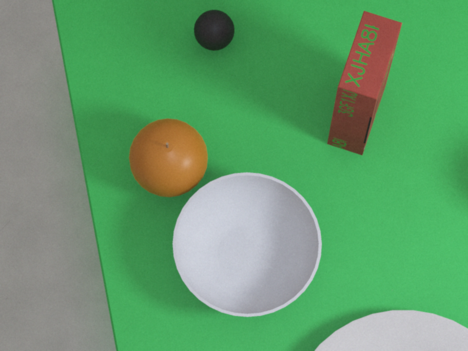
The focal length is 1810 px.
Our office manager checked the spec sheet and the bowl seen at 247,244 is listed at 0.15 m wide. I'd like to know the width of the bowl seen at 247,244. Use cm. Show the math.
Actual span ≈ 15.0 cm (as stated)
Answer: 15.0 cm
